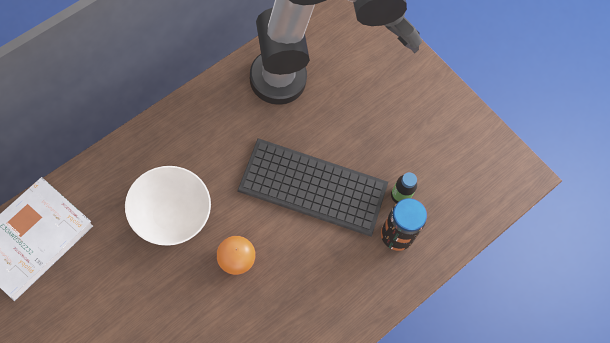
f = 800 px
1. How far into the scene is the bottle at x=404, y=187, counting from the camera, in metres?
1.68 metres
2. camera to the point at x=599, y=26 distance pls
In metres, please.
3.04 metres
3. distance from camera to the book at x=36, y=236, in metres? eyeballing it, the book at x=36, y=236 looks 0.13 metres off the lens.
1.61 metres
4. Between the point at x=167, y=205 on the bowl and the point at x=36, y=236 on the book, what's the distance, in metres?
0.27 metres
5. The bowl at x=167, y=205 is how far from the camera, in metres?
1.69 metres
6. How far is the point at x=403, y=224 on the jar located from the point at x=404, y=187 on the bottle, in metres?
0.12 metres
